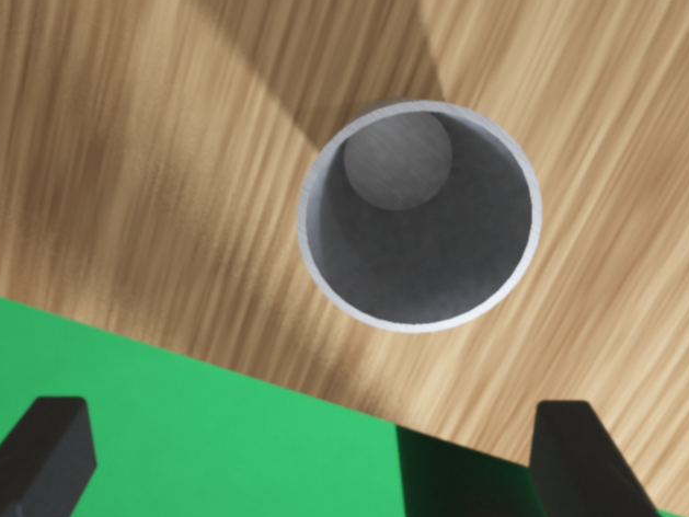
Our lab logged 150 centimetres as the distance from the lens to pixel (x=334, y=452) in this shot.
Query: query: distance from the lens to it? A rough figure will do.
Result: I'll go with the given 150 centimetres.
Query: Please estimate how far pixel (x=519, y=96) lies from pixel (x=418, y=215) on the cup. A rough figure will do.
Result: 9 centimetres
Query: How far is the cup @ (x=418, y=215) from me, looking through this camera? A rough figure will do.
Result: Depth: 37 centimetres.
